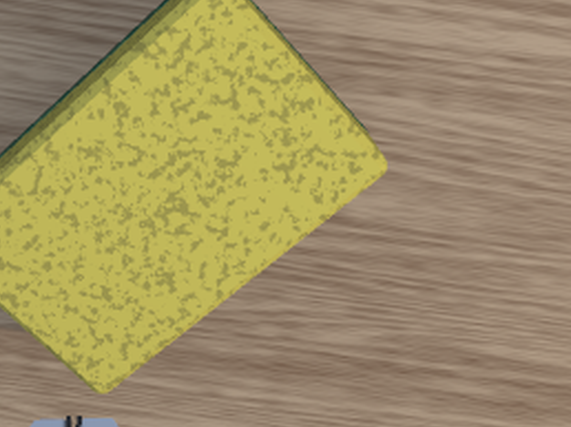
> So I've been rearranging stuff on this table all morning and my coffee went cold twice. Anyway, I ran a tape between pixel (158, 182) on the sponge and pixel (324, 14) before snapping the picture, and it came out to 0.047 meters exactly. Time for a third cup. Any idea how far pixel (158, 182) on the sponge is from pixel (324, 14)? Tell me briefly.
0.047 meters
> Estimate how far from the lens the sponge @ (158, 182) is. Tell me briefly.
The depth is 0.165 meters.
